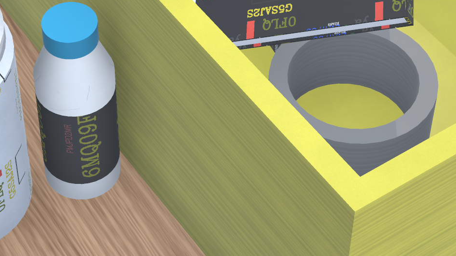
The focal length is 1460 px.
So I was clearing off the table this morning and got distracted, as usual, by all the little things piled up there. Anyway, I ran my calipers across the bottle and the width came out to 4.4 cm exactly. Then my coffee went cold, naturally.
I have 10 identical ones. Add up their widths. That comes to 44 cm.
